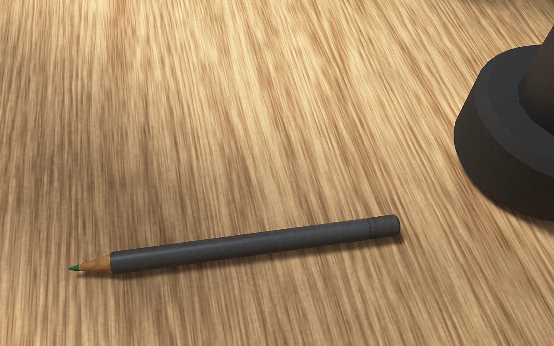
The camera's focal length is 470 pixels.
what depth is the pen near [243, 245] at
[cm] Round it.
18cm
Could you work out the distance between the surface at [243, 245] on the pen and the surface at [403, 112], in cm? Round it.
10cm
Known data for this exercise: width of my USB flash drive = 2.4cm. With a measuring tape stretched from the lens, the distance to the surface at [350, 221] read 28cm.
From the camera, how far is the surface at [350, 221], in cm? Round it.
28cm
